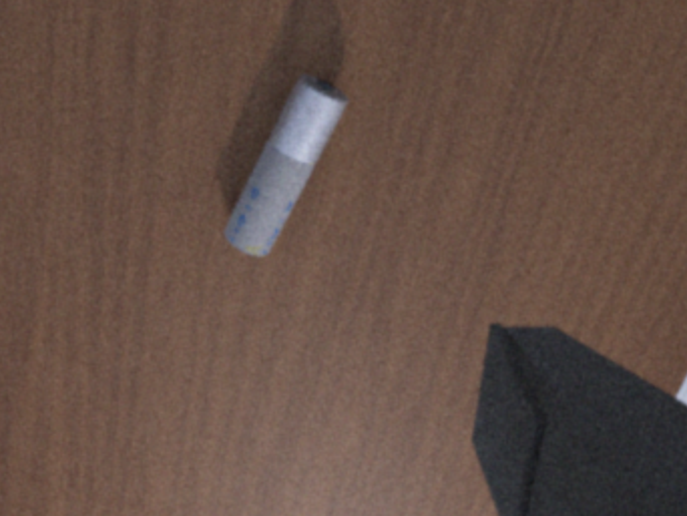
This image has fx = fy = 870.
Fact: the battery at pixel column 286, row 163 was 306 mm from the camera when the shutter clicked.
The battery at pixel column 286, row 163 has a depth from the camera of 306 mm.
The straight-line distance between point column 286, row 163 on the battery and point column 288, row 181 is 7 mm.
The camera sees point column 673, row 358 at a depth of 384 mm.
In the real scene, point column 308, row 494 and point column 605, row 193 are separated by 189 mm, point to point.
